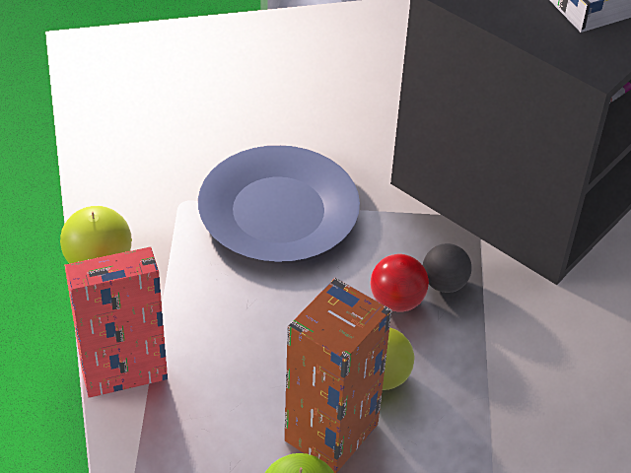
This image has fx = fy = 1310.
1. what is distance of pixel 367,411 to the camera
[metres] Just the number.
1.36
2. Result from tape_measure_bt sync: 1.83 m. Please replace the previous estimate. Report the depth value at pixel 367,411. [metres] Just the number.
1.83
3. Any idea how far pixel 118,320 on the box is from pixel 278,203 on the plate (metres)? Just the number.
0.47
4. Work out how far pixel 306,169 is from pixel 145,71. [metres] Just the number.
0.4
